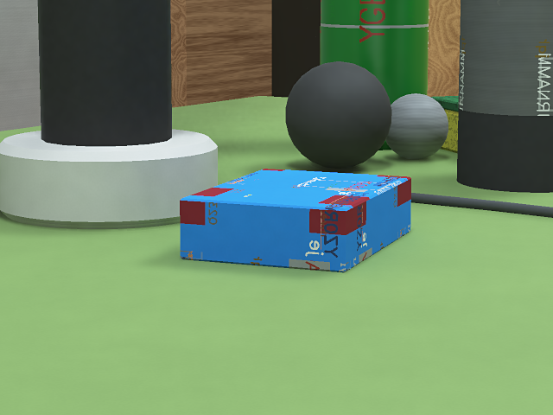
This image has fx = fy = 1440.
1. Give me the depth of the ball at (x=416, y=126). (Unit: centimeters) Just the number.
85.5
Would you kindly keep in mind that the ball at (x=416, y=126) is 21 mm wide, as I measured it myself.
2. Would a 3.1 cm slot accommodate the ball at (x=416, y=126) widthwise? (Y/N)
Y
